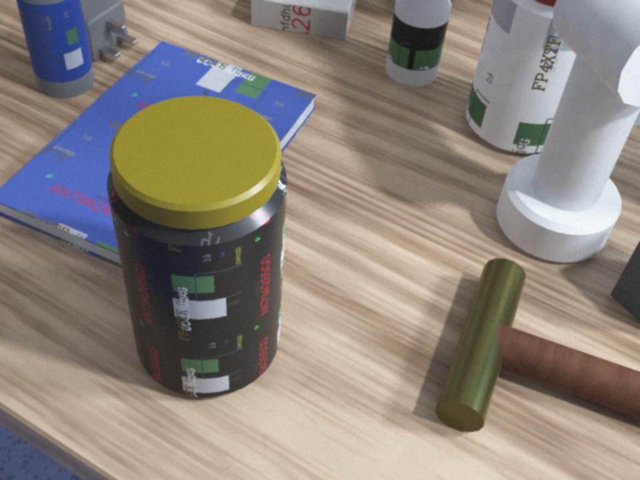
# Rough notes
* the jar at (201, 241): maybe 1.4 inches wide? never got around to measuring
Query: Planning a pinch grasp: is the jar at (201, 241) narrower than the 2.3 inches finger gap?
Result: No.
